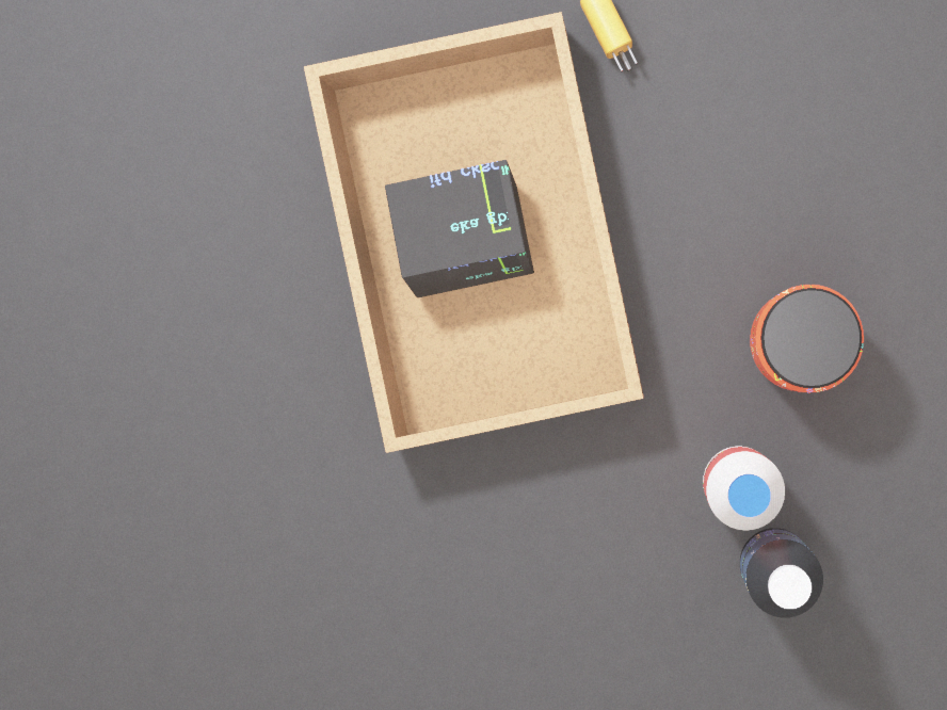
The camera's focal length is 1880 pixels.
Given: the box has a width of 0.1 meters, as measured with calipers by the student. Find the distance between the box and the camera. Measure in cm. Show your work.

True size ≈ 10.0 cm (from the question)
Edges: (396, 242), (521, 216)
Size in pixels = √((521 - 396)² + (242 - 216)²) = 128 px
Depth = focal length × true size / size in pixels = 1880 × 10.0 / 128 = 146.9 cm
